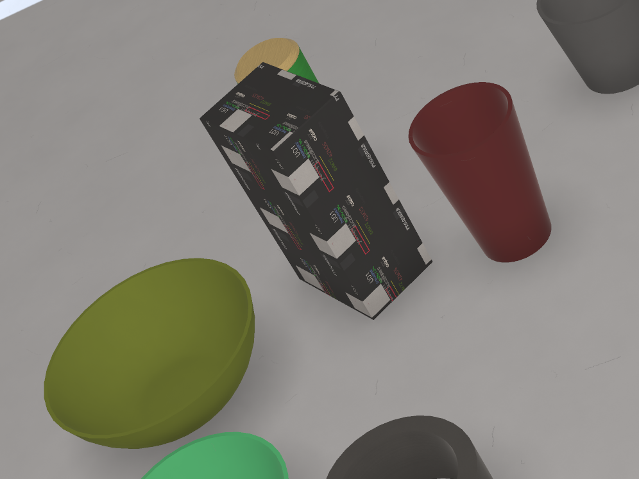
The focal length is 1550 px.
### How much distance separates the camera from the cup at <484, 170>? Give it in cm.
Roughly 101.2 cm

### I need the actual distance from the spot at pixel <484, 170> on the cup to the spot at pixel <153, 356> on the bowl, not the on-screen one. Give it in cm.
Roughly 30.4 cm

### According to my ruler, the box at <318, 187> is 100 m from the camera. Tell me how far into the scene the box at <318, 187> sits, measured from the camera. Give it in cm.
I think there's been a mix-up: it looks like 102.7 cm, not 100 m.

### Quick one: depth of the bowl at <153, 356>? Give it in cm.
Roughly 115.8 cm

